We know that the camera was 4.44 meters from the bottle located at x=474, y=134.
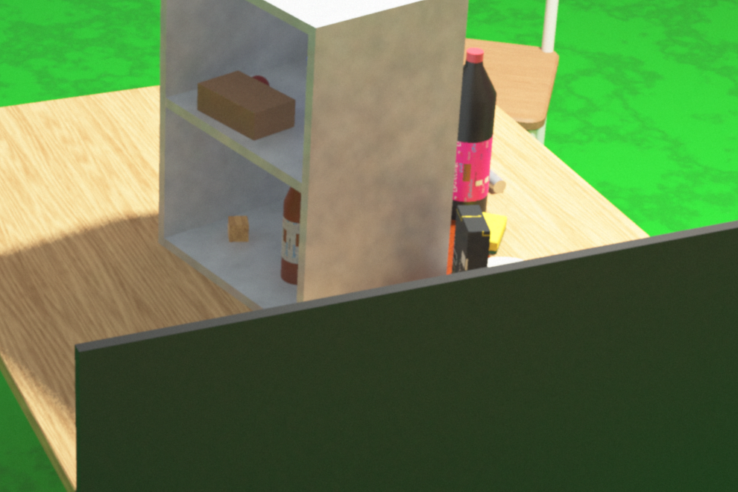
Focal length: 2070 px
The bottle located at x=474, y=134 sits 4.44 meters from the camera.
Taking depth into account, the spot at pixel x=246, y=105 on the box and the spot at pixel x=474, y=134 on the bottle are 0.61 meters apart.
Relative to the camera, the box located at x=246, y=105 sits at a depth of 4.05 meters.
